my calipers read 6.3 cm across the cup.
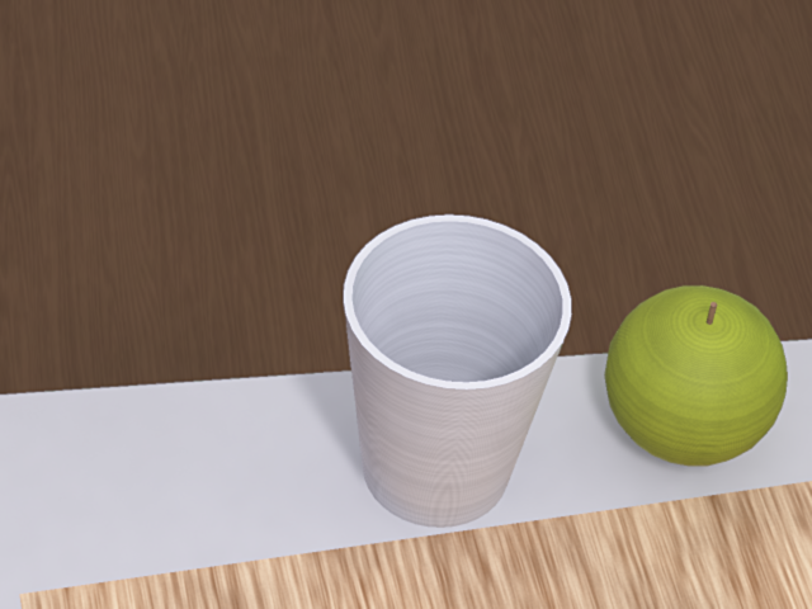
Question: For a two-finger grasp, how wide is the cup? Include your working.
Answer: Real span: about 6.3 cm (given)
There's nothing to calculate: the width is 6.3 cm.
